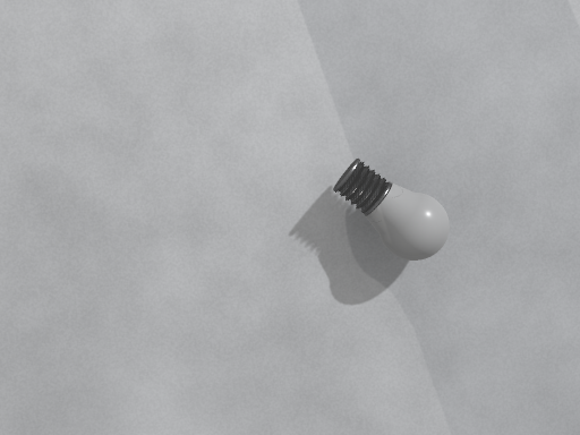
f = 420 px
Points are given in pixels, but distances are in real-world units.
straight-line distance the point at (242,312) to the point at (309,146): 5.5 cm
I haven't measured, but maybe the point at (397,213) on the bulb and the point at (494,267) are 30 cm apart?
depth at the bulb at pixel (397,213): 11.2 cm
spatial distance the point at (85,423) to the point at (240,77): 11.6 cm
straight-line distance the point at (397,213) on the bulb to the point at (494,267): 4.3 cm
